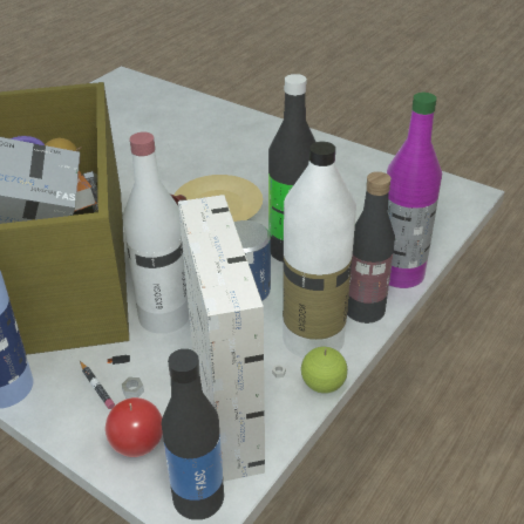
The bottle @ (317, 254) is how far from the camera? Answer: 897 millimeters
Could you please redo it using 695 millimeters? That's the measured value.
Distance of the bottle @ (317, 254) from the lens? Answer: 695 millimeters
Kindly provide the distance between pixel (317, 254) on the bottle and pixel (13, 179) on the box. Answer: 313 millimeters
